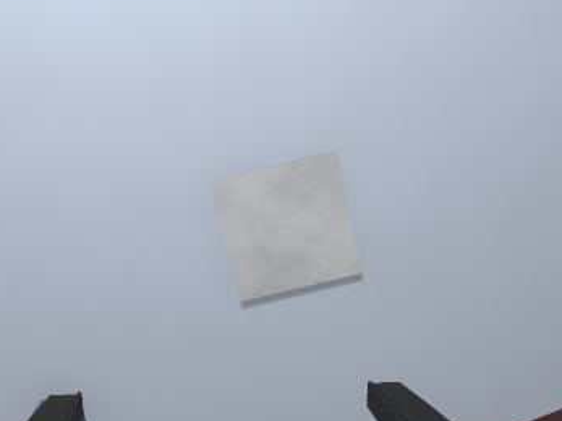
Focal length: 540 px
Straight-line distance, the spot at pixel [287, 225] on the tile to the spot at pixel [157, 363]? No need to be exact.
0.16 meters
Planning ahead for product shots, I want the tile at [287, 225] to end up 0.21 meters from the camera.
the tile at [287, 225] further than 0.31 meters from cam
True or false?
True
